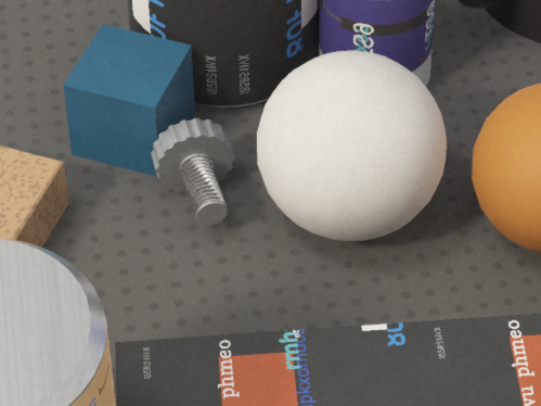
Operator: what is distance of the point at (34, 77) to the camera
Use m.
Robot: around 0.77 meters
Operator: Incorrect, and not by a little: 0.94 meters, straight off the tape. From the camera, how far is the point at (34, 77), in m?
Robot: 0.94 meters
